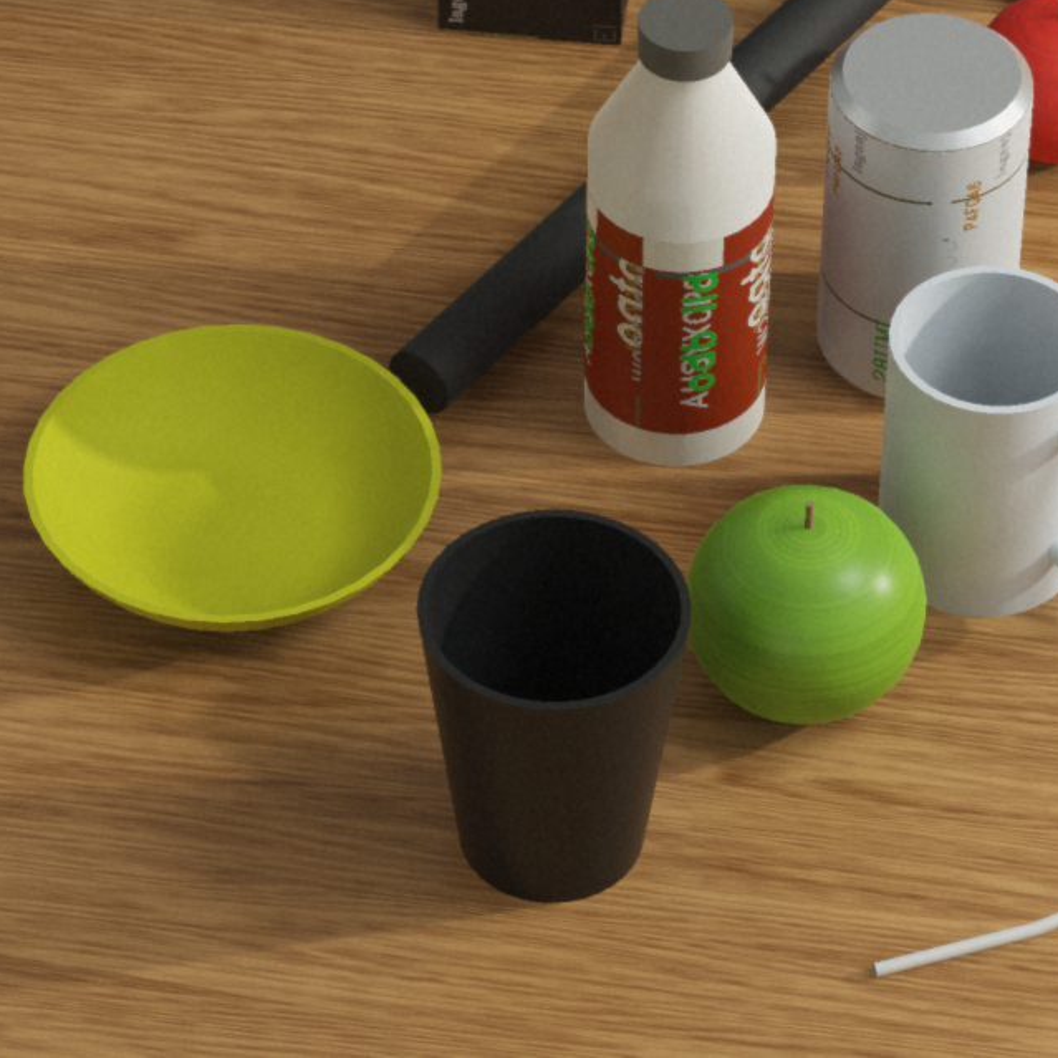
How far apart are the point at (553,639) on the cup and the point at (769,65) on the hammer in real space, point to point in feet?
1
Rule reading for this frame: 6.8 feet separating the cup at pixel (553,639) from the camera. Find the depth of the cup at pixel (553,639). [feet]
6.8
